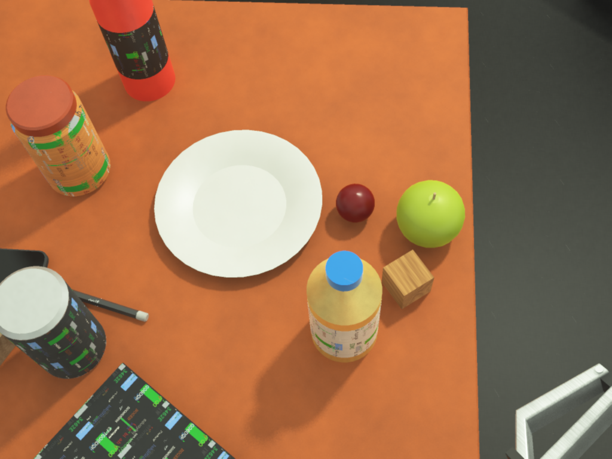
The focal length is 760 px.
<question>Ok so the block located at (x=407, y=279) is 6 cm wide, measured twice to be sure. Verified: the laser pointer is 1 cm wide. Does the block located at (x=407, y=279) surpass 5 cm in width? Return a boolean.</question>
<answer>true</answer>
